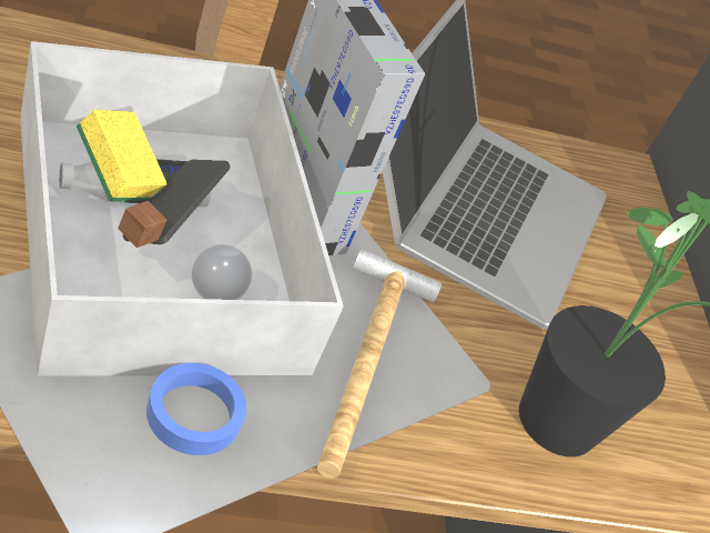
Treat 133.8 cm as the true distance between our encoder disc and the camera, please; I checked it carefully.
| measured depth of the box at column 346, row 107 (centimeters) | 128.5 |
